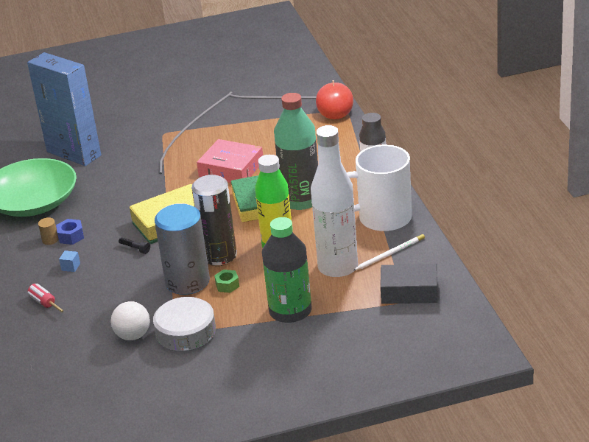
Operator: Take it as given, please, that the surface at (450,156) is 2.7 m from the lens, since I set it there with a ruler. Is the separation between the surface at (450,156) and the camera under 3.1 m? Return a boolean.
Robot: true
